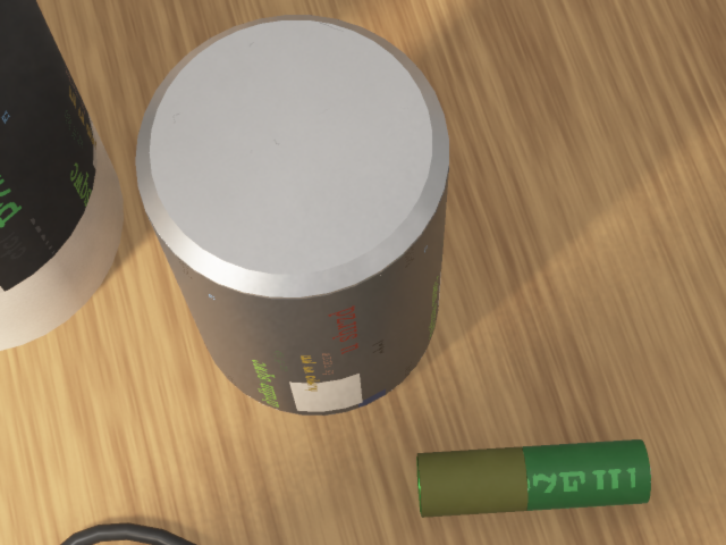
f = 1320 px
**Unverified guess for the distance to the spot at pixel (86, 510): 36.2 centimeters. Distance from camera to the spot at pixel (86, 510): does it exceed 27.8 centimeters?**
yep

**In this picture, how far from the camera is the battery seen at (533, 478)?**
I'd say 36.9 centimeters.

